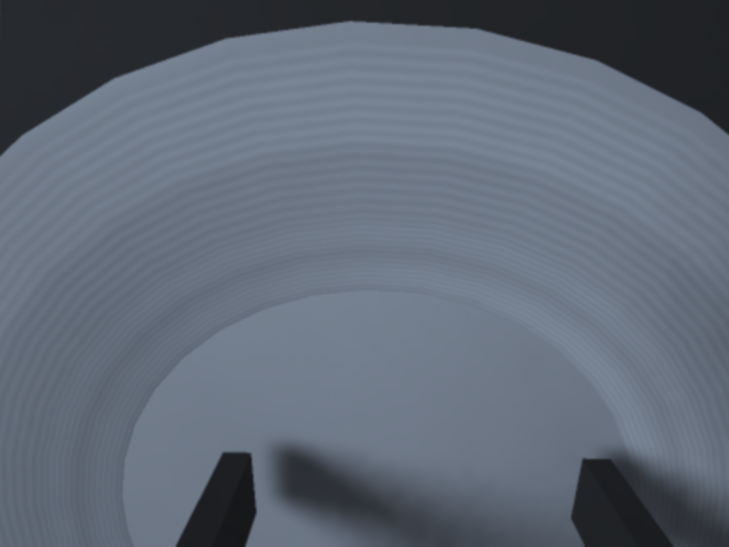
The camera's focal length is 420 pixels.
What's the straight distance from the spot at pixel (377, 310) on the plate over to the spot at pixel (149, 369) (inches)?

Somewhere around 2.3 inches.

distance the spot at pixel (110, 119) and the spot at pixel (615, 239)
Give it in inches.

roughly 4 inches

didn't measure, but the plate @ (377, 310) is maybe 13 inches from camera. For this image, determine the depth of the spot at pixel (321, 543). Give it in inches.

That's 4.8 inches.

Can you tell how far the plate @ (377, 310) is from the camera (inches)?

Close to 3.9 inches.

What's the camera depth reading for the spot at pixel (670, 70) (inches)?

About 3.4 inches from the camera.

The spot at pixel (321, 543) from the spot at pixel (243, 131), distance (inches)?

Approximately 4.5 inches.

